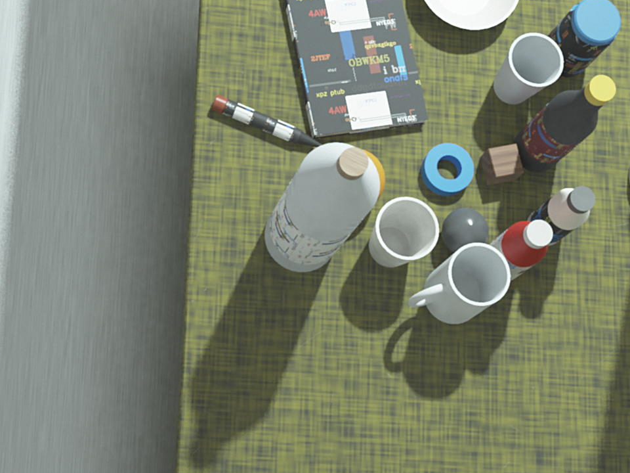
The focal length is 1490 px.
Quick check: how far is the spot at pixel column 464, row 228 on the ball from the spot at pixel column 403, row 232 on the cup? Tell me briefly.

That's roughly 0.08m.

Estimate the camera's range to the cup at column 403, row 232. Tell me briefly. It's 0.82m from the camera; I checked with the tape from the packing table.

Depth: 0.82m.

